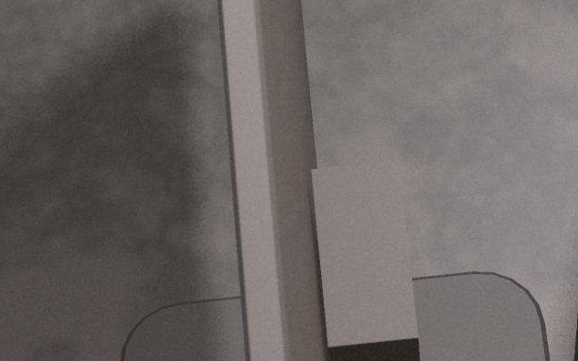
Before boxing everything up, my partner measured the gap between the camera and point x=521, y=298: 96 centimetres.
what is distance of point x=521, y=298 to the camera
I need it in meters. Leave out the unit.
0.96
